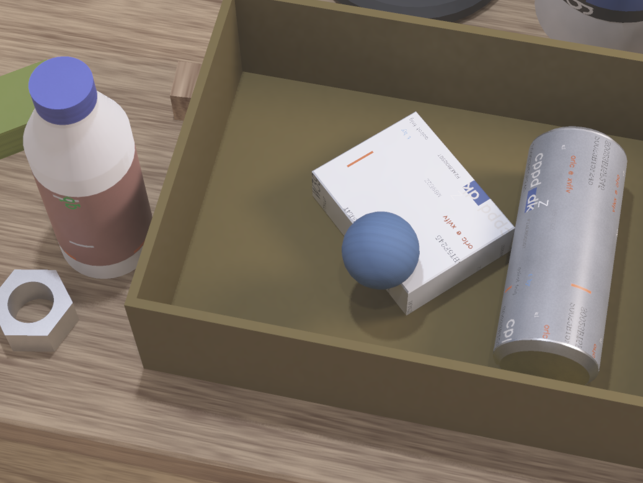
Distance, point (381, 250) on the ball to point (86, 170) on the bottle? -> 14.9 cm.
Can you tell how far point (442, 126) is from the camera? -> 80 cm.
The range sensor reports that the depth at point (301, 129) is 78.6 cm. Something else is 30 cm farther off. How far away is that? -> 108.6 cm.
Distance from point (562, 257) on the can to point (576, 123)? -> 12.3 cm.
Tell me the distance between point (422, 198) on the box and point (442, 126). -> 7 cm.
